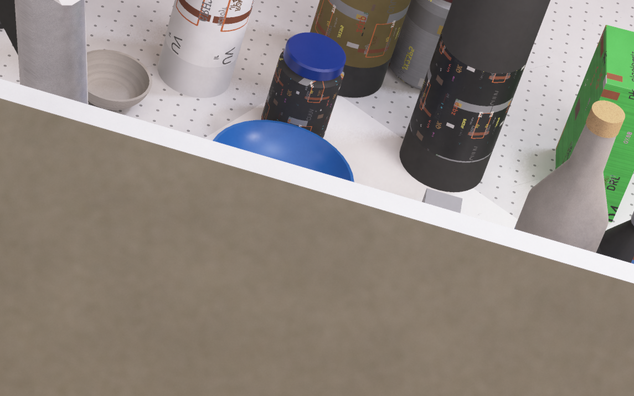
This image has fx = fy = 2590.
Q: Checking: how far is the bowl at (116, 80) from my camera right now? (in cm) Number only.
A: 258
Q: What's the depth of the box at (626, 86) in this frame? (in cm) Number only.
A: 251
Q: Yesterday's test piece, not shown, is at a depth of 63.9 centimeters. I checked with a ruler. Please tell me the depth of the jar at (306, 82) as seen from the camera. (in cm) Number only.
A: 252
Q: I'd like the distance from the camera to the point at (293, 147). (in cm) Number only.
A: 255
